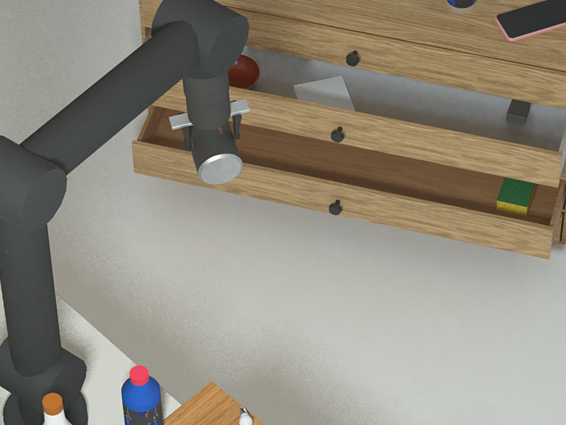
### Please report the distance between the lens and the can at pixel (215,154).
3.88 m

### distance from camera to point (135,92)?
3.57 m

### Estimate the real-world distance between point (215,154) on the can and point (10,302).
0.46 m

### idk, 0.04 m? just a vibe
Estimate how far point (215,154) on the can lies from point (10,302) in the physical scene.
0.46 m

